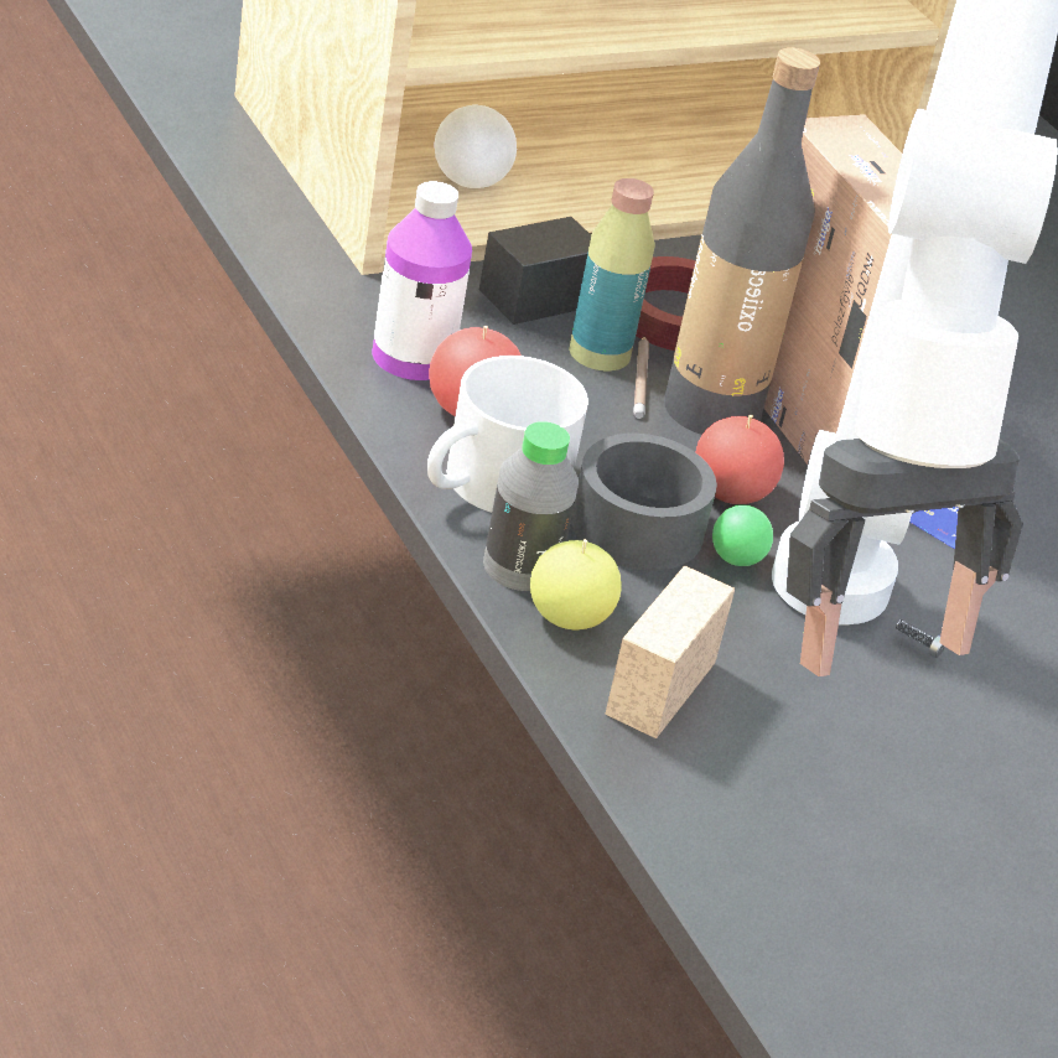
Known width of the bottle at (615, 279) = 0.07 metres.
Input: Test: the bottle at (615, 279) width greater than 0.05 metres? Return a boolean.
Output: true
